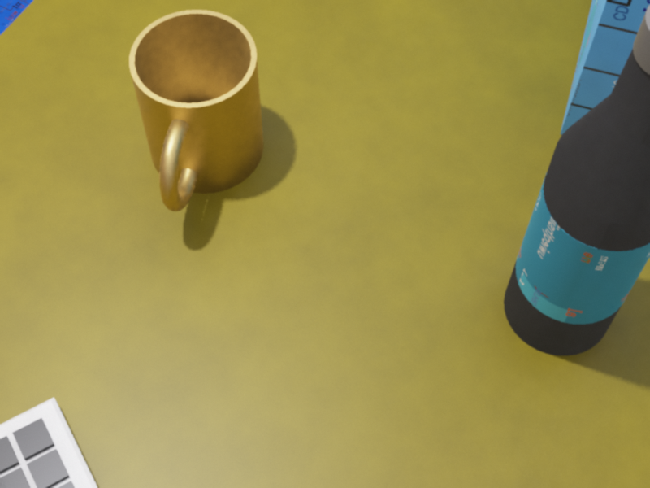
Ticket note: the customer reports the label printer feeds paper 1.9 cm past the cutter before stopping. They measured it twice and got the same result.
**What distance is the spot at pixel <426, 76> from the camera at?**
65.2 cm.

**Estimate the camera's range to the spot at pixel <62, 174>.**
61.1 cm.

